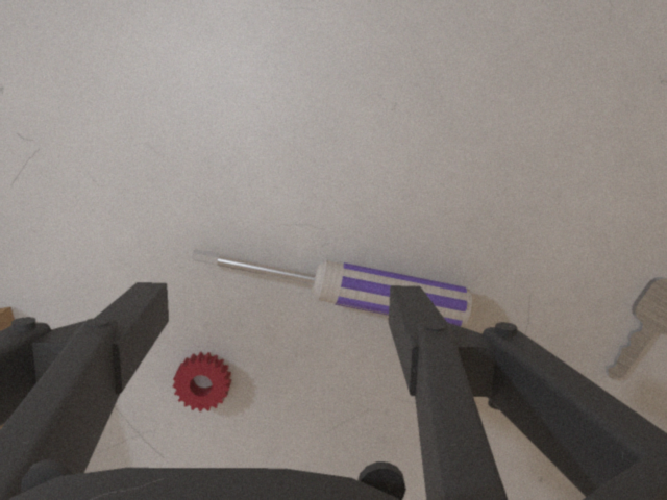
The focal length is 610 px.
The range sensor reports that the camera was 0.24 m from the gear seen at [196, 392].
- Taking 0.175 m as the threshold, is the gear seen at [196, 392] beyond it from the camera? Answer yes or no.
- Yes.
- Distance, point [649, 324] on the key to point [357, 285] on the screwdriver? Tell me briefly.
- From point [649, 324] on the key to point [357, 285] on the screwdriver it is 0.121 m.
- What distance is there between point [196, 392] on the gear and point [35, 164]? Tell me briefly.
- A straight line from point [196, 392] on the gear to point [35, 164] would be 0.106 m long.
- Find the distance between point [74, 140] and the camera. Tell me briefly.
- The range from the camera to point [74, 140] is 0.223 m.
